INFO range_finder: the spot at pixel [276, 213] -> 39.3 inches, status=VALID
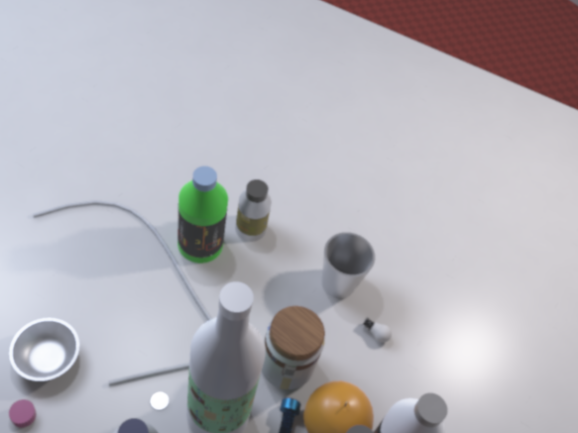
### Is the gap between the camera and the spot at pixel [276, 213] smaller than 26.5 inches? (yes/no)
no

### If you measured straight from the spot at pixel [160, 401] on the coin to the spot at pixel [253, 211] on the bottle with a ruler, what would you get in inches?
10 inches

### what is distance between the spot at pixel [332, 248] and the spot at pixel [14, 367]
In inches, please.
I get 15.6 inches.

